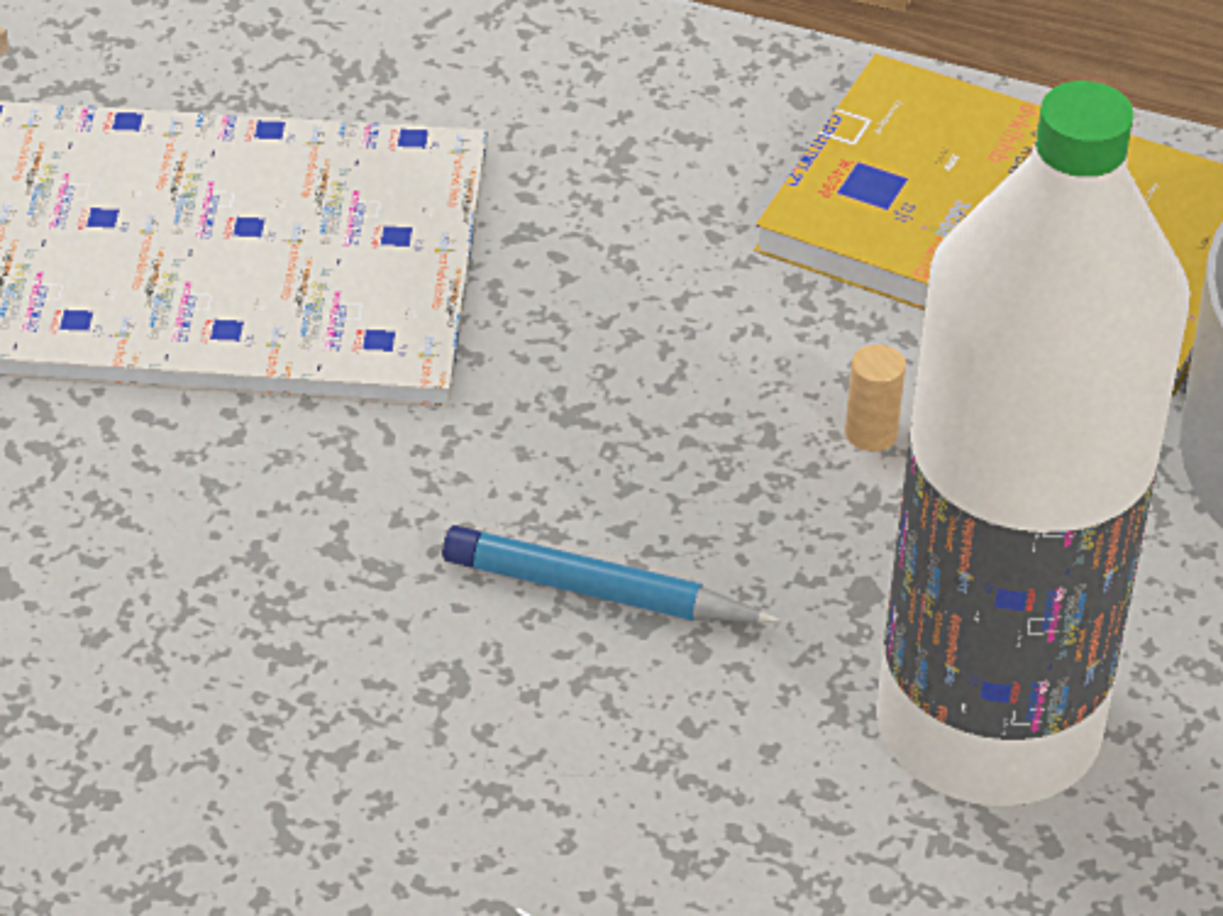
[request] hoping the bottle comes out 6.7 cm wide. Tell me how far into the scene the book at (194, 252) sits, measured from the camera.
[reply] That's 152.5 cm.
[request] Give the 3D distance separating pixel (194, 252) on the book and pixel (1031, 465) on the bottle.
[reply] Somewhere around 47 cm.
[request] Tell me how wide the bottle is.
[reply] 8.6 cm, roughly.
